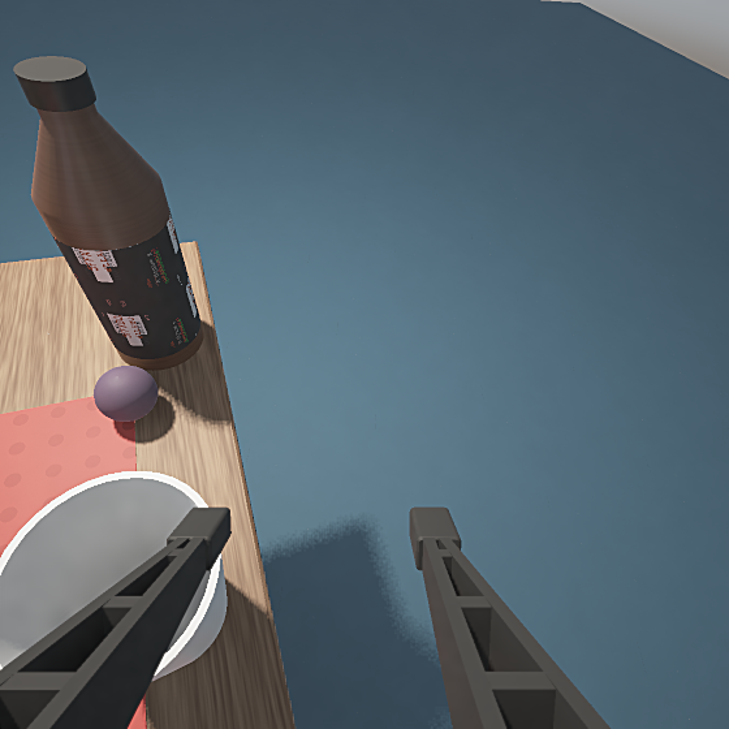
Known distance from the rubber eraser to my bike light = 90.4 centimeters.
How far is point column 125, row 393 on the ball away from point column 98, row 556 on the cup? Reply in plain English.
The vector from point column 125, row 393 on the ball to point column 98, row 556 on the cup has a length of 11.2 centimeters.
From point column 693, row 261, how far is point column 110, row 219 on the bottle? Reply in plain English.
The direct distance between point column 110, row 219 on the bottle and point column 693, row 261 works out to 219.2 centimeters.
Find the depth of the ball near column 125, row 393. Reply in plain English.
The ball near column 125, row 393 has a depth from the camera of 28 centimeters.
